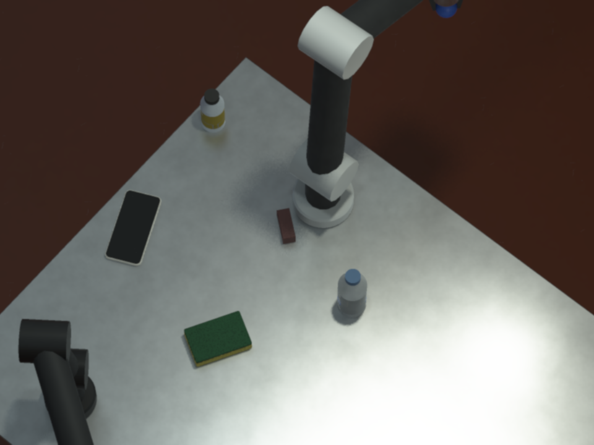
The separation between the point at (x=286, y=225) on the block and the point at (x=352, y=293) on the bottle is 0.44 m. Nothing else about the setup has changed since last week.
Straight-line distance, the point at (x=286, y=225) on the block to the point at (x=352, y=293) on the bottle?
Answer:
The straight-line distance between the point at (x=286, y=225) on the block and the point at (x=352, y=293) on the bottle is 0.44 m.
